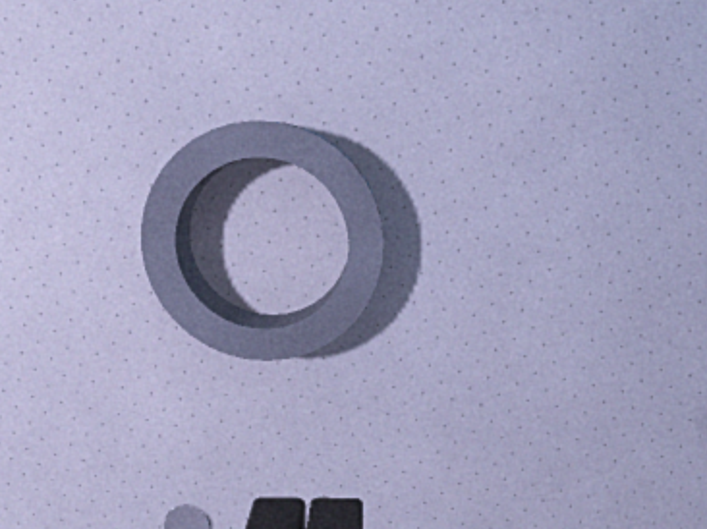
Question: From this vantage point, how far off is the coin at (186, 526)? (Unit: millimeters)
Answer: Looks like 342 mm.

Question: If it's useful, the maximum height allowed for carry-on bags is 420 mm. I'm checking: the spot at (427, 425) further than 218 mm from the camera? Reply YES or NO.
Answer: YES

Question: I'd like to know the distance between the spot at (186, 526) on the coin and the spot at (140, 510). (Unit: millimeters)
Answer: Close to 26 mm.

